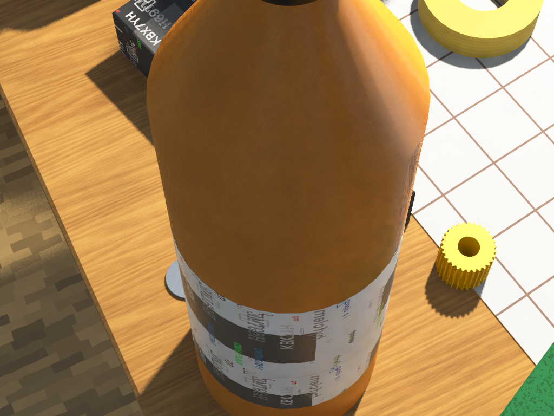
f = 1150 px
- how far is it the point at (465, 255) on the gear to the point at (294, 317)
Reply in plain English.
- A straight line from the point at (465, 255) on the gear to the point at (294, 317) would be 19.6 centimetres long.
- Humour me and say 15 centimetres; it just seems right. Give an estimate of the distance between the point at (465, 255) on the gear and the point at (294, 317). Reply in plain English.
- Measured in 3D, the distance from the point at (465, 255) on the gear to the point at (294, 317) is 19.6 centimetres.
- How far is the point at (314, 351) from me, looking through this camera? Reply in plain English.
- The distance from the camera to the point at (314, 351) is 44.5 centimetres.
